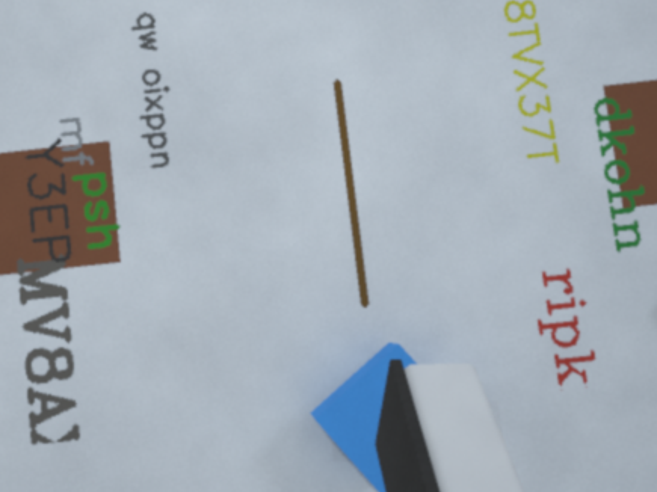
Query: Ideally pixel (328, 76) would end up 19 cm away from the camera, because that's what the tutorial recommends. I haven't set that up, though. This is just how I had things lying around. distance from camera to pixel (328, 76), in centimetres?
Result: 23.6 cm.
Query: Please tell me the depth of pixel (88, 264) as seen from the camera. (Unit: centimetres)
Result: 22.2 cm.
